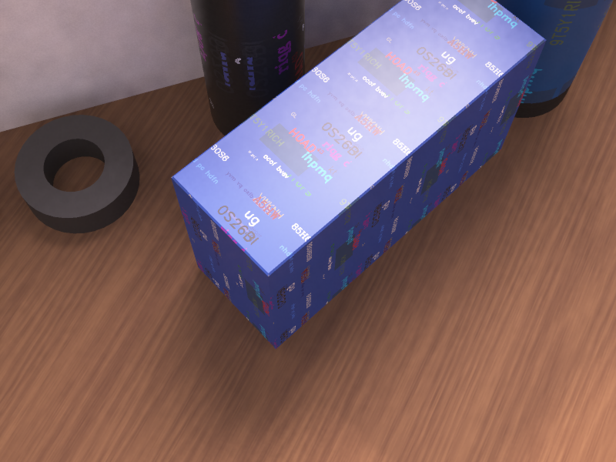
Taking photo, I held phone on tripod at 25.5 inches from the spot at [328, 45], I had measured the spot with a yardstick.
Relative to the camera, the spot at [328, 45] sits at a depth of 25.5 inches.
